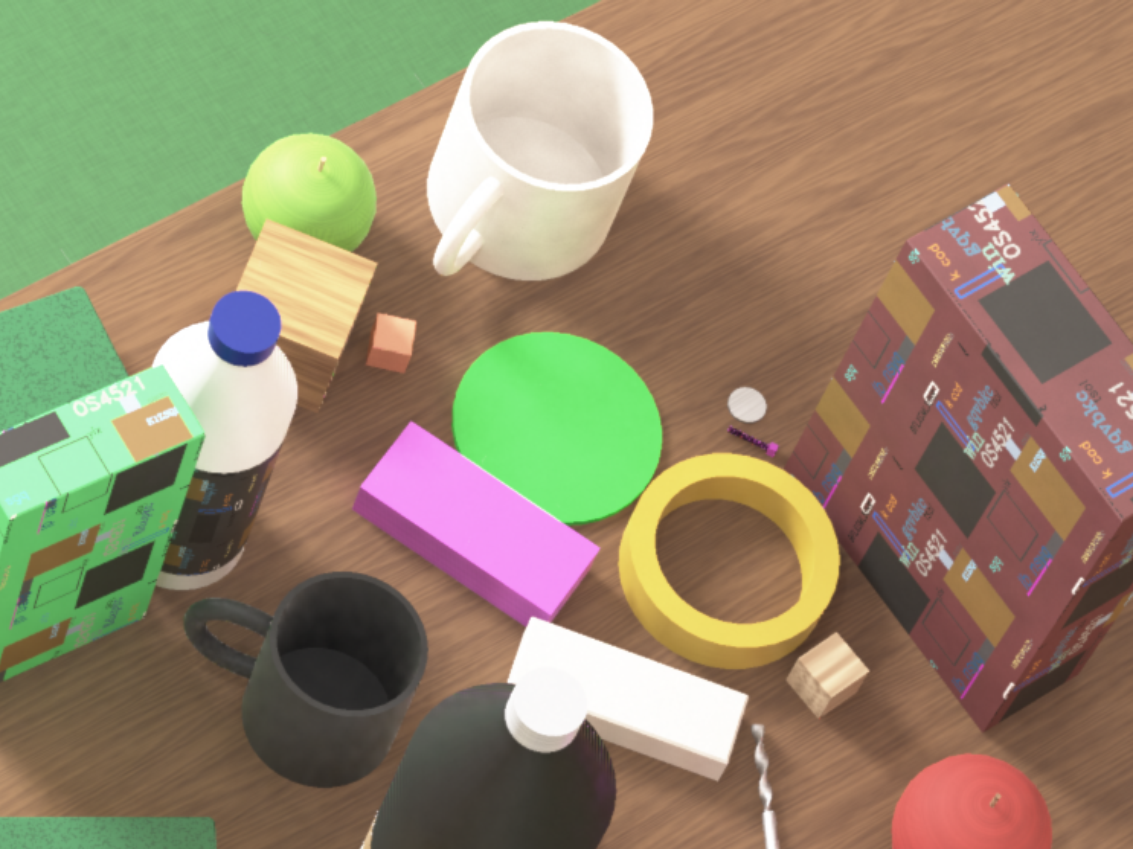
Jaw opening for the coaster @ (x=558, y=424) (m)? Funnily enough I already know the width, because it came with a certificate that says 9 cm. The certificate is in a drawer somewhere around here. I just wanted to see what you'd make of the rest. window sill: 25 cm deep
0.09 meters wide.
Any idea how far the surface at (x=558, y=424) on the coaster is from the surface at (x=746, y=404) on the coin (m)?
I get 0.09 meters.
